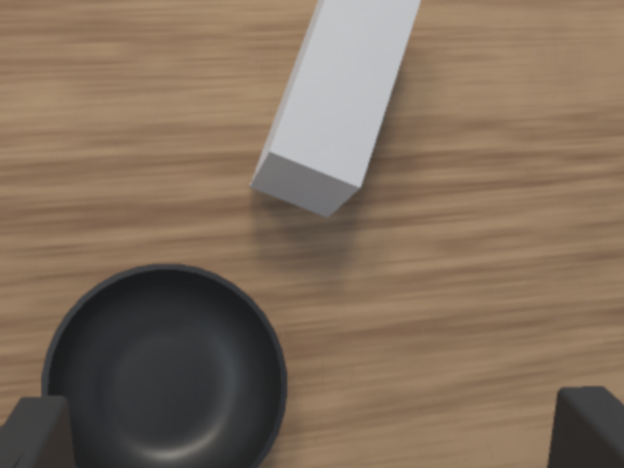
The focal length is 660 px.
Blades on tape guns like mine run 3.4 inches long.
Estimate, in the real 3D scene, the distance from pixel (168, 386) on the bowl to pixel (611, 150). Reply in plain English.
About 11.8 inches apart.
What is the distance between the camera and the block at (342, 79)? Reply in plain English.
Roughly 12.9 inches from the viewpoint.
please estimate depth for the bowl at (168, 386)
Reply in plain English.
That's 12.4 inches.
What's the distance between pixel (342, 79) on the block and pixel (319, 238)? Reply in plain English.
About 3.3 inches.
